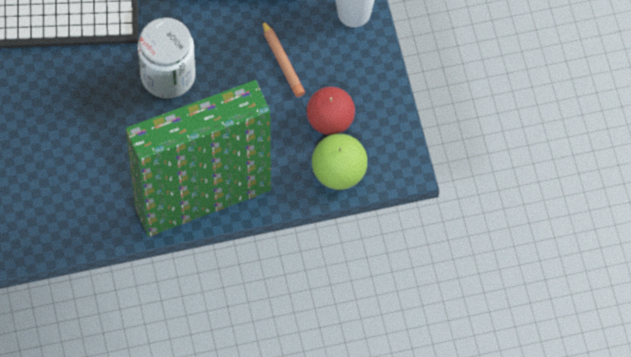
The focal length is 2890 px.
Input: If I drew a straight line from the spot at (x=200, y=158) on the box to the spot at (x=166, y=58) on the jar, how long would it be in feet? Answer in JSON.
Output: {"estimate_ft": 0.7}
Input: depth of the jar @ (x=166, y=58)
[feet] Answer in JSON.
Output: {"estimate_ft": 13.7}
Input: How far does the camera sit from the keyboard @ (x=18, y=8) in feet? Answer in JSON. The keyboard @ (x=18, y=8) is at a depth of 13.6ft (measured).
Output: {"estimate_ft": 13.6}
